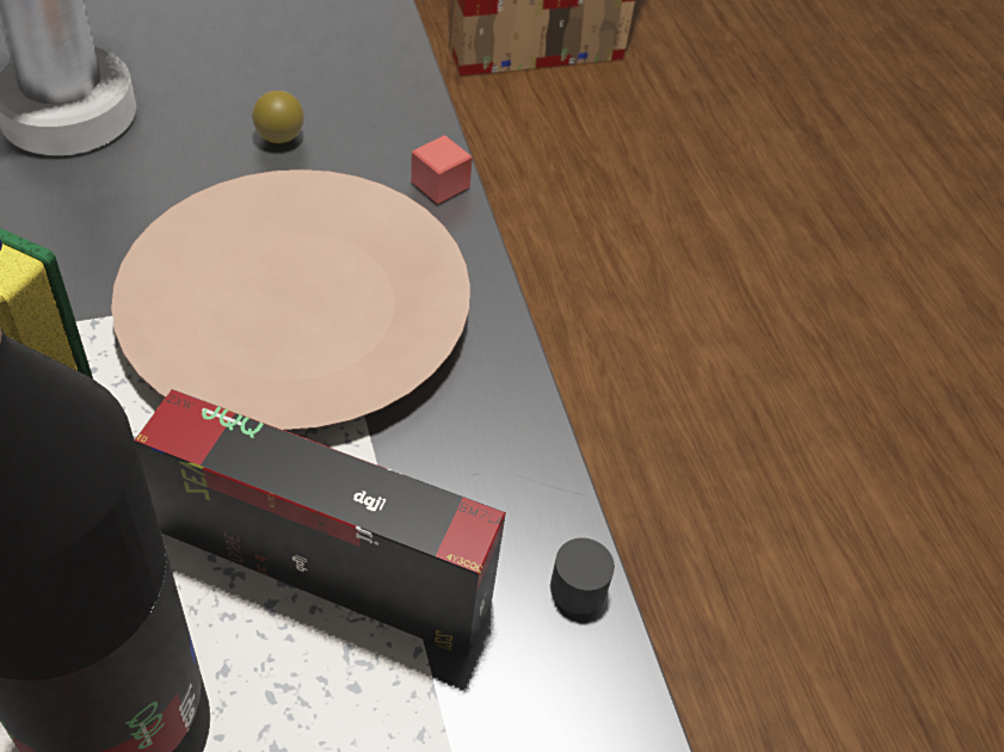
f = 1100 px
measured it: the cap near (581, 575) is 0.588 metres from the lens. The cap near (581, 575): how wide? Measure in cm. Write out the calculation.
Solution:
Distance from the camera = 58.8 cm (as stated)
Edge pixels: (554, 567), (608, 584)
Apparent size = sqrt((608 - 554)**2 + (584 - 567)**2) = 57 px
True size = distance from the camera * apparent size / focal length = 58.8 * 57 / 1100 = 3.0 cm
